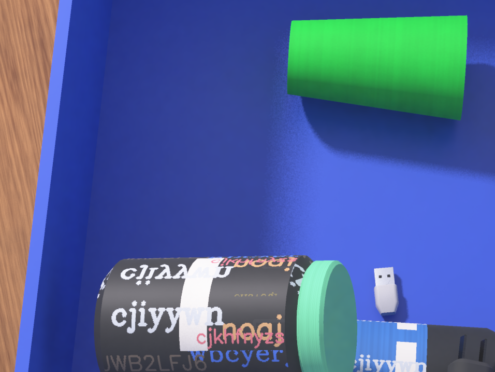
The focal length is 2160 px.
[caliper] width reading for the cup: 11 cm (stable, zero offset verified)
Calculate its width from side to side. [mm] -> 110 millimeters
